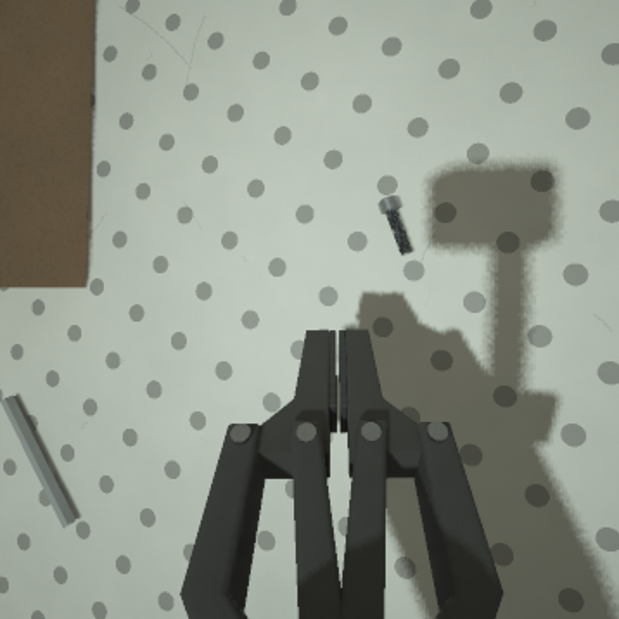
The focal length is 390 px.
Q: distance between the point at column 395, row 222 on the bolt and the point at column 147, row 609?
229 millimetres.
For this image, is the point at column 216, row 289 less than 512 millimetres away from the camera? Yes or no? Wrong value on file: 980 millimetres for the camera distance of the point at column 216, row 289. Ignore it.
Yes.
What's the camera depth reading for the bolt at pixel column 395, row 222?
165 millimetres.
